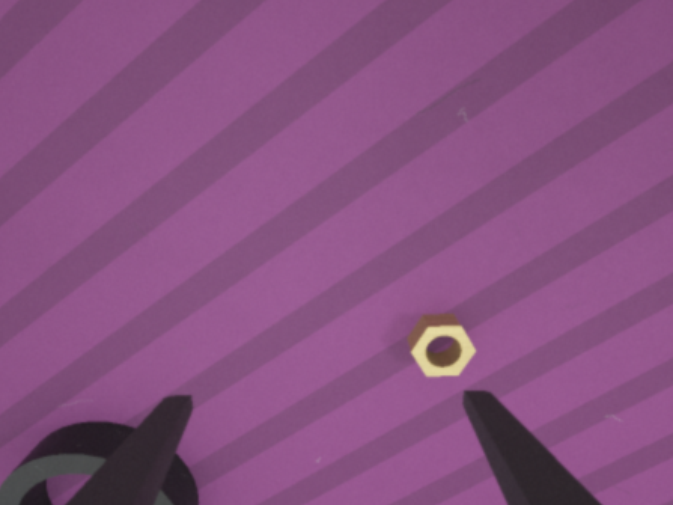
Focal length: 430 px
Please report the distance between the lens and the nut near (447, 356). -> 8 in
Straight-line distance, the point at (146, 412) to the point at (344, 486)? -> 5 in
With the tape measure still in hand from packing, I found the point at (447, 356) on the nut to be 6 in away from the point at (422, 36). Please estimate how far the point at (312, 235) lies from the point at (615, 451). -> 8 in
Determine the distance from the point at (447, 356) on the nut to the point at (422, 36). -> 6 in
